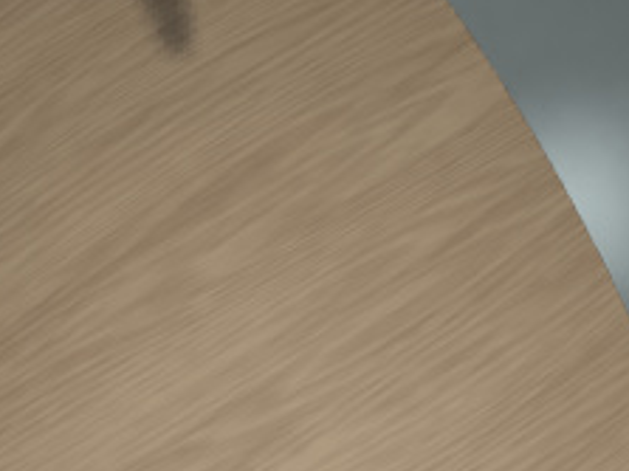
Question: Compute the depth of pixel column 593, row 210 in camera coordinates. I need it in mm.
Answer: 1161mm

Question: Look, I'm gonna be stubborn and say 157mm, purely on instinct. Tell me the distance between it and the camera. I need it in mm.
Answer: 1161mm

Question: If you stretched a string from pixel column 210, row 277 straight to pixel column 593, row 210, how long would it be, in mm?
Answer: 949mm

